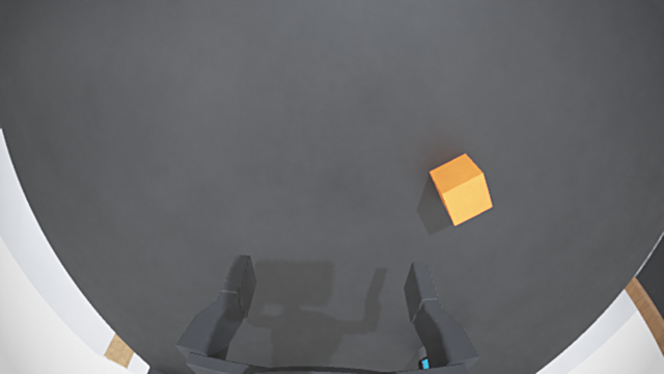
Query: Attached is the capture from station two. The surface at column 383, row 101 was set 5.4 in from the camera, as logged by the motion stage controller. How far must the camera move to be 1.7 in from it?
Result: 3.7 in
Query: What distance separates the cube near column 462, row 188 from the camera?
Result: 5.2 in
